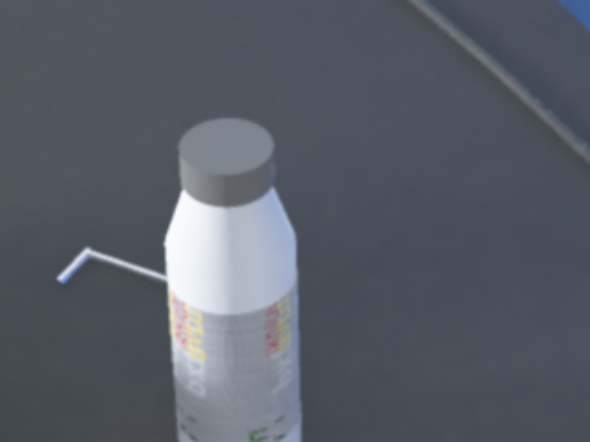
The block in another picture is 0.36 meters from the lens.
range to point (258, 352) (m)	0.835
